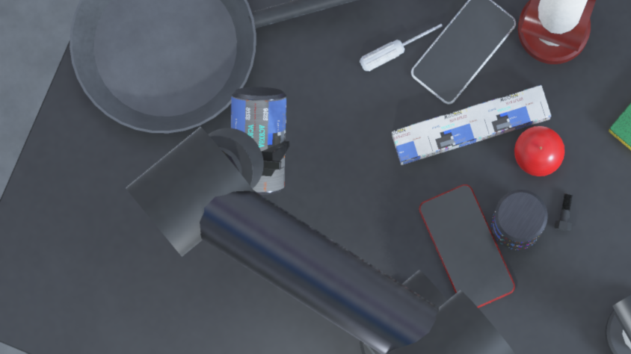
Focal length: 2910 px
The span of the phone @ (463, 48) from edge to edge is 0.07 metres.
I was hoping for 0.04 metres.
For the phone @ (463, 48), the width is 0.07 metres.
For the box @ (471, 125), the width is 0.04 metres.
